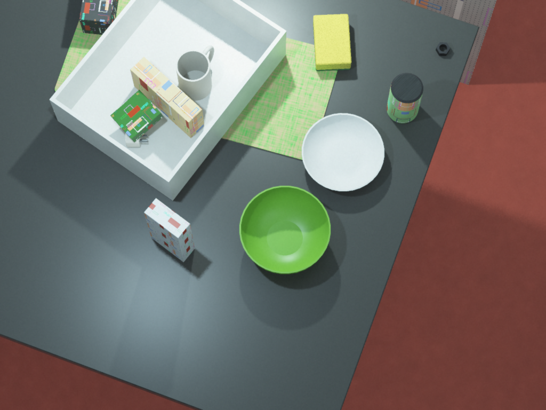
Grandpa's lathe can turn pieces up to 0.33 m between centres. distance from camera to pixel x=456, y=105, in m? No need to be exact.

4.1

